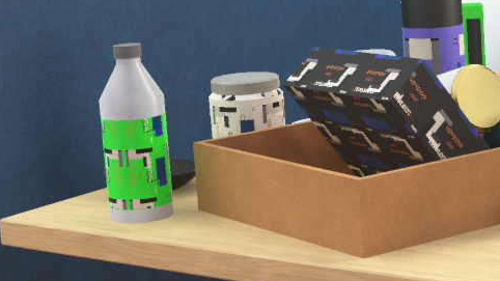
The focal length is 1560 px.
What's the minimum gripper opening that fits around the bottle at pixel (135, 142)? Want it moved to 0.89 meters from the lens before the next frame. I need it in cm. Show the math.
Distance ≈ 166.3 cm
Opposite edges: (103, 135), (166, 130)
Size in the image = √((166 - 103)² + (135 - 130)²) = 63 px
Actual size = distance · size in the image / focal length = 166.3 · 63 / 1560 = 6.7 cm
